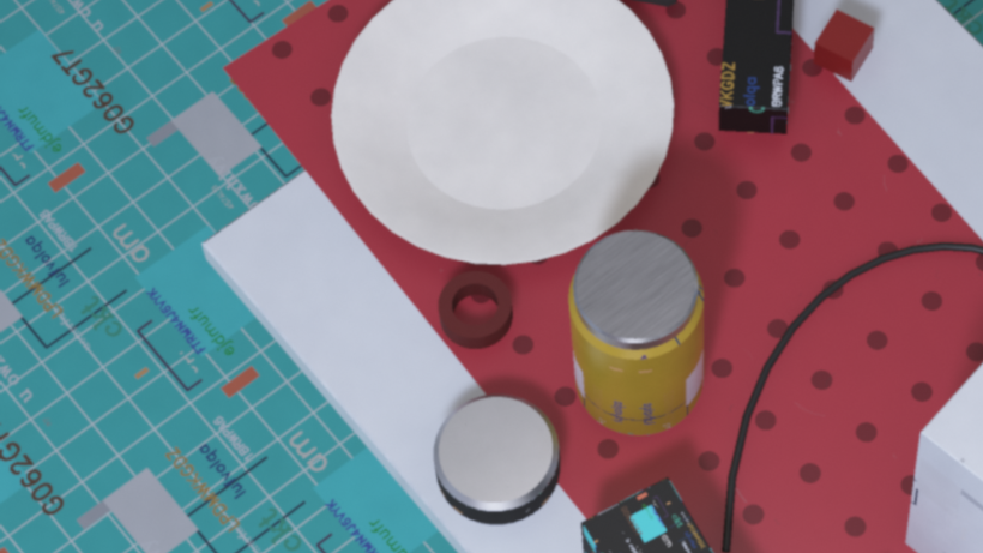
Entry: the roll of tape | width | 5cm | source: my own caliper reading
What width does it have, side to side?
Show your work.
Real size = 5.0 cm (from the question)
So the width is 5.0 cm.
